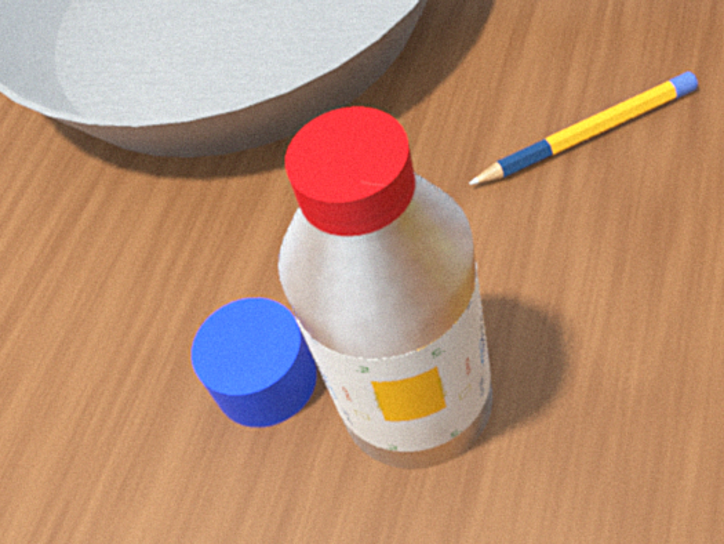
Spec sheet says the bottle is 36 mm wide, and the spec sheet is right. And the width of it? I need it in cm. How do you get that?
Actual size ≈ 3.6 cm (given)
Answer: 3.6 cm
